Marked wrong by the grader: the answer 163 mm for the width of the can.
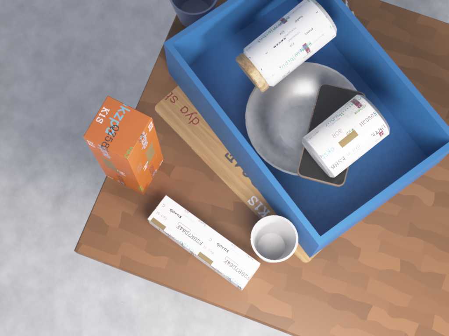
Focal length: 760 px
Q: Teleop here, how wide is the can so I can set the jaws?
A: roughly 73 mm
